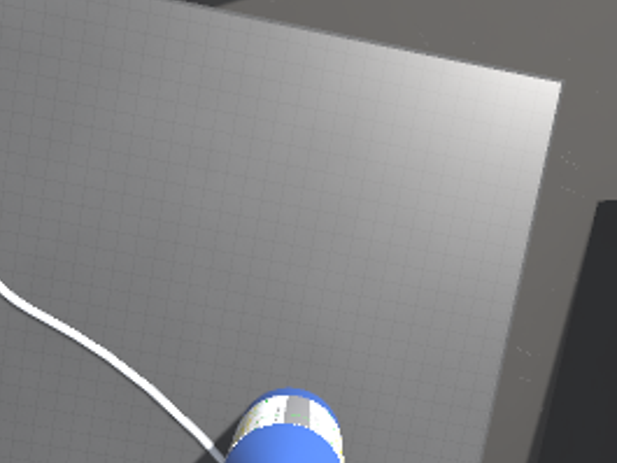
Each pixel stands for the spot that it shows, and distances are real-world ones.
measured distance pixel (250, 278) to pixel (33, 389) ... 10.7 cm
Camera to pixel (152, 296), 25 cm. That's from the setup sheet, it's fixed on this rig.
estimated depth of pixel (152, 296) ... 25 cm
